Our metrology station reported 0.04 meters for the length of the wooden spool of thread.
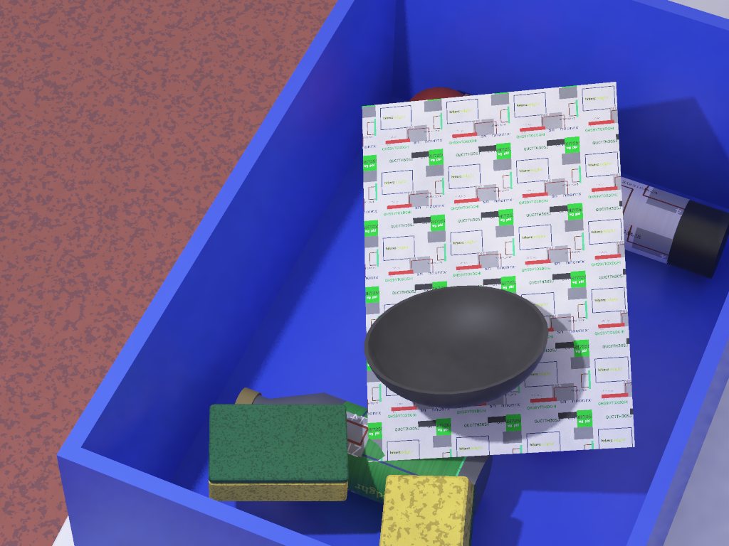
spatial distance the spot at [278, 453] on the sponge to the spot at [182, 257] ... 0.17 meters.
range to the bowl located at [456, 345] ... 1.59 meters.
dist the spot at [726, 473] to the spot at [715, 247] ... 0.2 meters.
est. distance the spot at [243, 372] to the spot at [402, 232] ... 0.2 meters.
